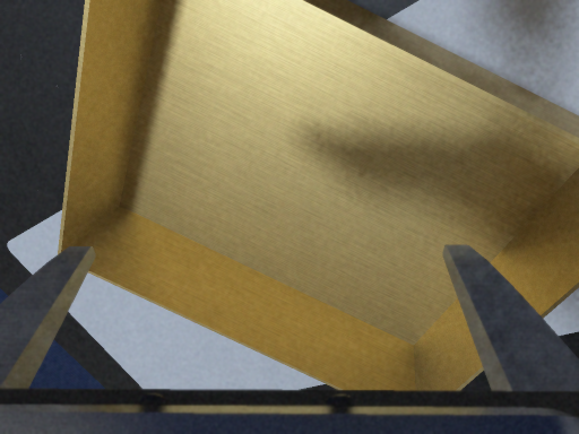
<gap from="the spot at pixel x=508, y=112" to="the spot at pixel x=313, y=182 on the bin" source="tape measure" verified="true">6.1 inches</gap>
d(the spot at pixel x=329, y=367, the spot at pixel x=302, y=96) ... 9.1 inches.
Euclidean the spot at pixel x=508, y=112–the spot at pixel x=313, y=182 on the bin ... 6.1 inches.
